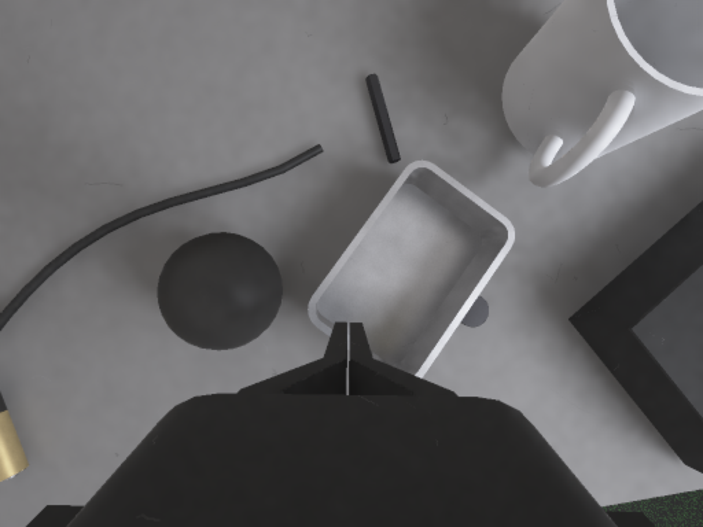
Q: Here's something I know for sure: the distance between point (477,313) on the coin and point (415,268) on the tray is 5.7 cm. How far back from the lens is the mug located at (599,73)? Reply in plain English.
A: That's 18.8 cm.
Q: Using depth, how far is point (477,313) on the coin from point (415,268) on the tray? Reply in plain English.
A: It comes to 5.7 cm.
